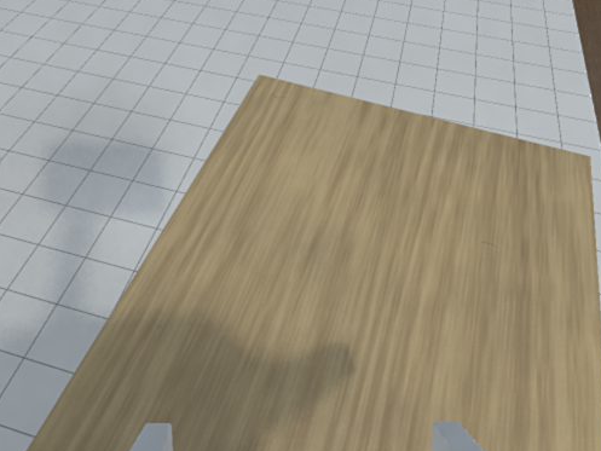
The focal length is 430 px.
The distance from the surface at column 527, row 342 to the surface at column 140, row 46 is 30.9 centimetres.
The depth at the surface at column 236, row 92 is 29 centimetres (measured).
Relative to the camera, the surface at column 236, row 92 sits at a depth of 29 centimetres.
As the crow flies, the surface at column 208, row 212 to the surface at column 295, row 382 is 10.1 centimetres.
